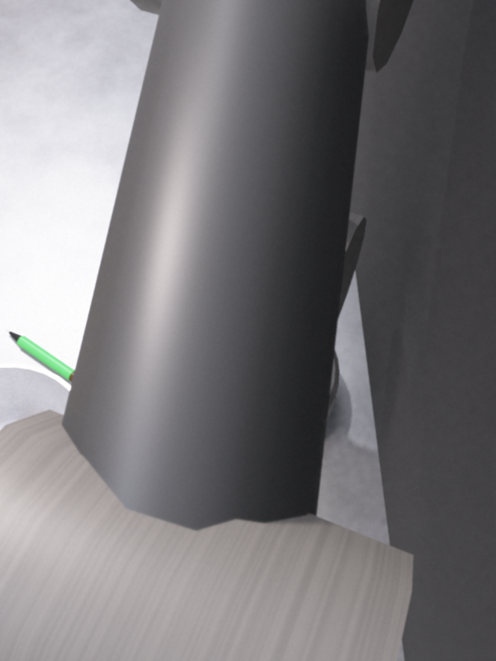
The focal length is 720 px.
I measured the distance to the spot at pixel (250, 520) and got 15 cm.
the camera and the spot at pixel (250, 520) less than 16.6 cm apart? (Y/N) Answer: Y
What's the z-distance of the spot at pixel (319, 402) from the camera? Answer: Measured from the camera, the spot at pixel (319, 402) is 17.3 cm away.
